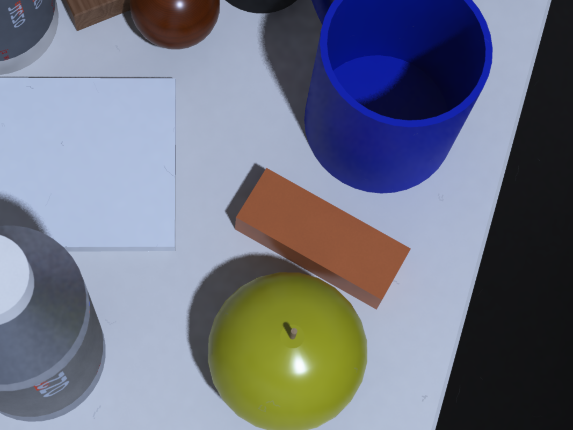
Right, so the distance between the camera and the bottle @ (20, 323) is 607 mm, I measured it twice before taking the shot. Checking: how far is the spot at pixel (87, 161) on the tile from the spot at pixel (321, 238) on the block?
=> 159 mm
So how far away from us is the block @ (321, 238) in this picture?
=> 773 mm
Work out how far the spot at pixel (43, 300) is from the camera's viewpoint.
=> 615 mm
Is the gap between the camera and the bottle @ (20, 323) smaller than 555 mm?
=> no
